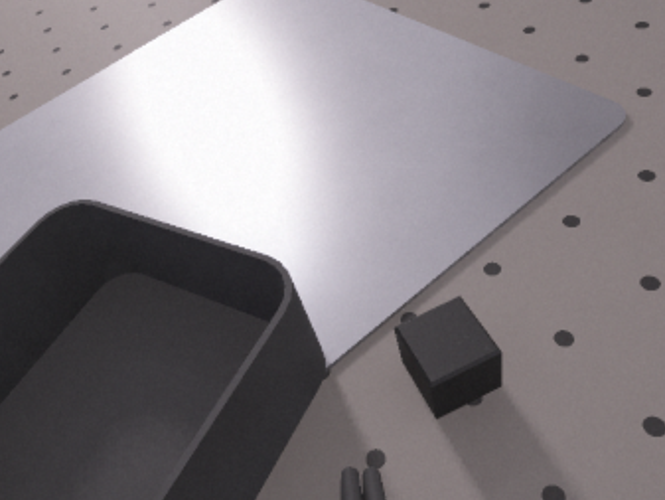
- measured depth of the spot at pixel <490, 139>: 0.28 meters.
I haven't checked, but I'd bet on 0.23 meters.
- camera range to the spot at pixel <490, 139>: 0.28 meters.
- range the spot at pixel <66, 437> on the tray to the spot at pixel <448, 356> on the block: 0.15 meters.
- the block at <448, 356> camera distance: 0.19 meters.
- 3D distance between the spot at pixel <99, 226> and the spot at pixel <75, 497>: 0.1 meters.
